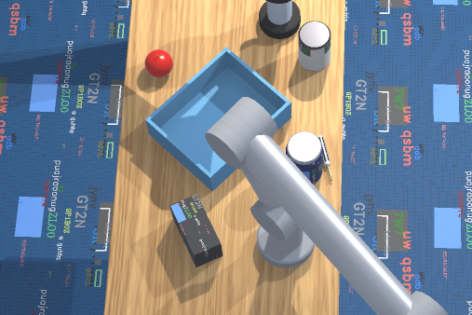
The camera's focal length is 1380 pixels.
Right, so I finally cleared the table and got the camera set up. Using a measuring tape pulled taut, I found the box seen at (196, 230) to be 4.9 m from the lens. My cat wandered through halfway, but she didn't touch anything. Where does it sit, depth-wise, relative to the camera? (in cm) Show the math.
Distance from the camera = 490.0 cm, as given
No estimate is needed, so the answer is 490.0 cm.
